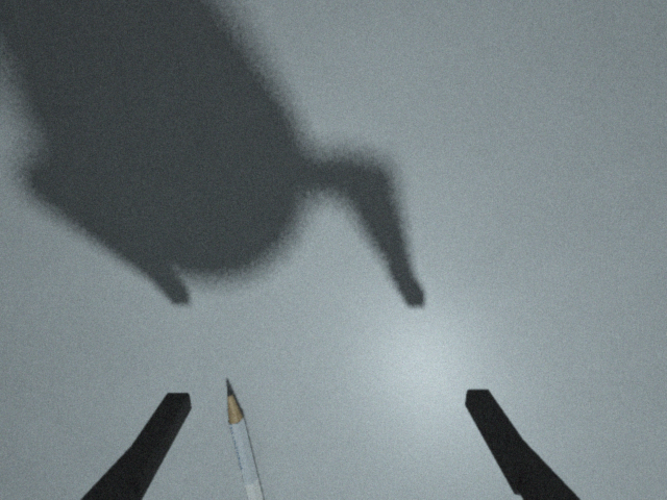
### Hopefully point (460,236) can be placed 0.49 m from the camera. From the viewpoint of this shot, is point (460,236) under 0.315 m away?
yep

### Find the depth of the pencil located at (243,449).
about 0.154 m

